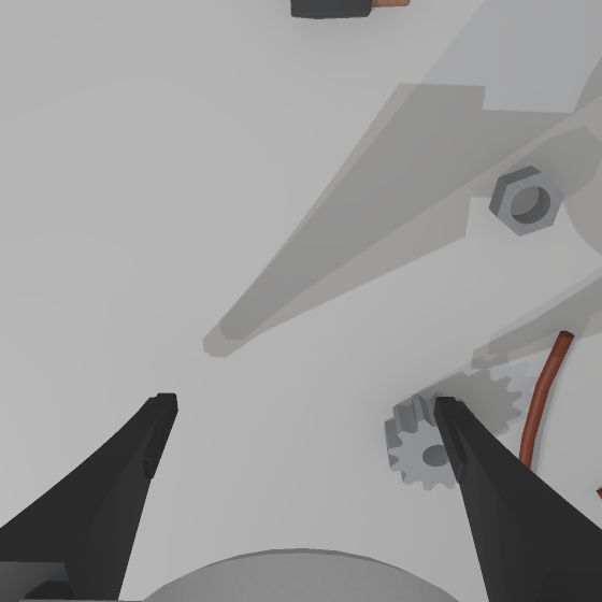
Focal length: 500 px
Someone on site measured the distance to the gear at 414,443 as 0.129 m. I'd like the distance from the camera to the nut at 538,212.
The nut at 538,212 sits 0.108 m from the camera.
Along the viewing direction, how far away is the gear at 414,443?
Measured from the camera, the gear at 414,443 is 0.129 m away.
